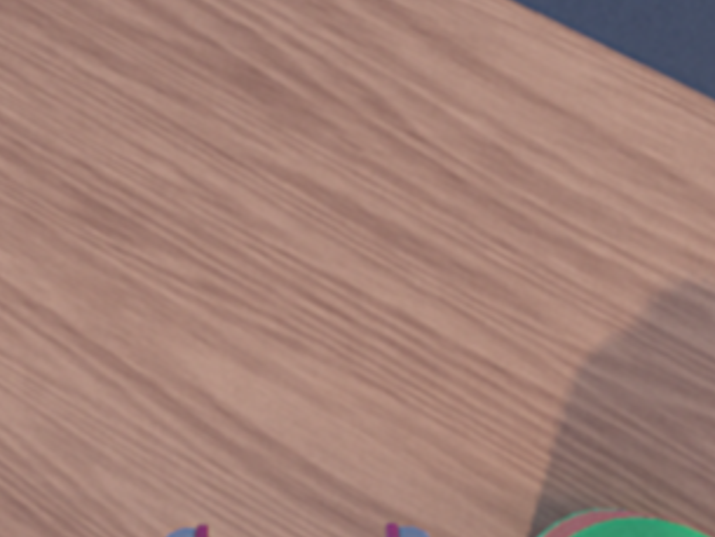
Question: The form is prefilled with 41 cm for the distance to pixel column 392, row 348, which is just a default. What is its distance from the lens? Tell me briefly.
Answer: 36.8 cm or so.

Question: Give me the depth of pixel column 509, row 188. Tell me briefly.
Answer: 37.3 cm from the camera.

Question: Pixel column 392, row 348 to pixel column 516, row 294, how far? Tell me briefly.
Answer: 4.3 cm

